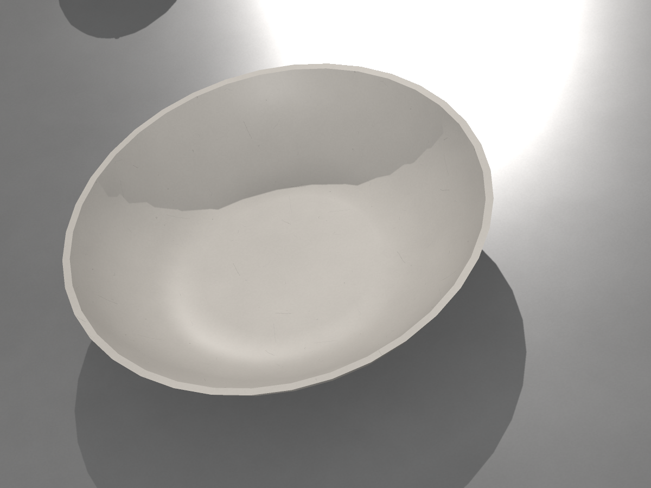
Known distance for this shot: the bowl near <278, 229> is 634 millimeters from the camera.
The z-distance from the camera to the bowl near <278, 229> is 634 millimeters.
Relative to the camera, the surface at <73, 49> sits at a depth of 736 millimeters.
